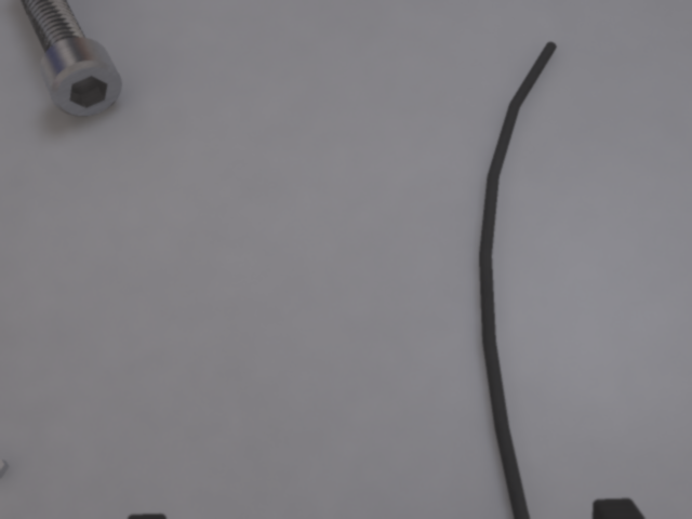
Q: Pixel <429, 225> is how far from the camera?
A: 8.8 inches.
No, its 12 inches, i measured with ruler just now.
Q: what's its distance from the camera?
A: The answer is 12 inches.
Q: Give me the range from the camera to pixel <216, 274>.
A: The camera is 11.8 inches from pixel <216, 274>.
